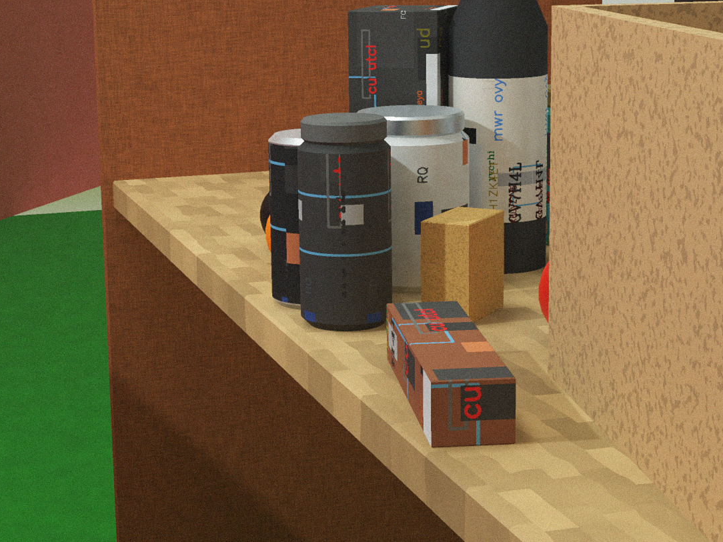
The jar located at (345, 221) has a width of 61 mm.
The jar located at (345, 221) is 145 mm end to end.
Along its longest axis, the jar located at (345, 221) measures 145 mm.
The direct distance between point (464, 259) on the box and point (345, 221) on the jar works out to 87 mm.
